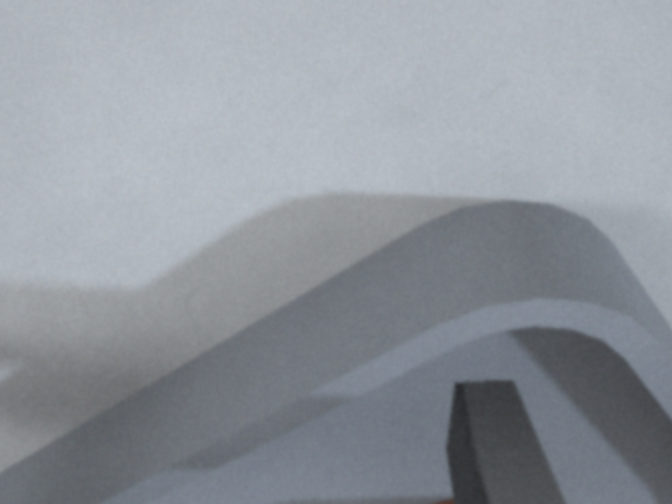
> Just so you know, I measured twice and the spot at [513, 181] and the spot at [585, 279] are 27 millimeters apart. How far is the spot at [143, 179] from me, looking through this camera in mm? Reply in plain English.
The depth is 169 millimeters.
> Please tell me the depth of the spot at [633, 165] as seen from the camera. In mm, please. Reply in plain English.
That's 172 millimeters.
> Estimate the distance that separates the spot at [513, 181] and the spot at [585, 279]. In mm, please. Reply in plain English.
It comes to 27 millimeters.
